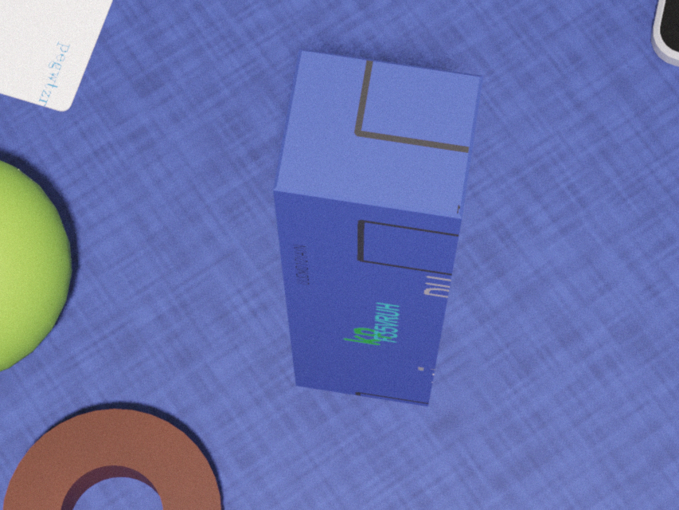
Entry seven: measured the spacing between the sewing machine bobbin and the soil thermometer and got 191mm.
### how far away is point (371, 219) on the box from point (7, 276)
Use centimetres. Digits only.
16

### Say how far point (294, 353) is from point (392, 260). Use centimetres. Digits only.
10.9

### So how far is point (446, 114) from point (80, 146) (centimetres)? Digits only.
22.8

